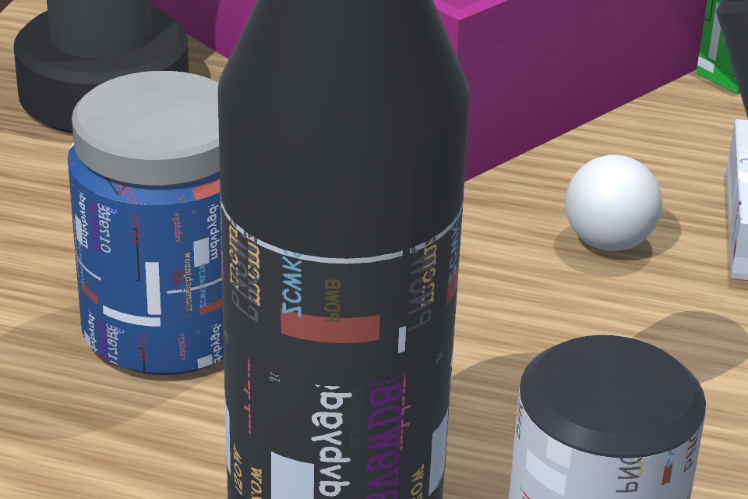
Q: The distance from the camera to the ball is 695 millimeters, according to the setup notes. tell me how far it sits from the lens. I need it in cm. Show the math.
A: Depth: about 69.5 cm (from the question)
There's nothing to calculate: the depth is 69.5 cm.
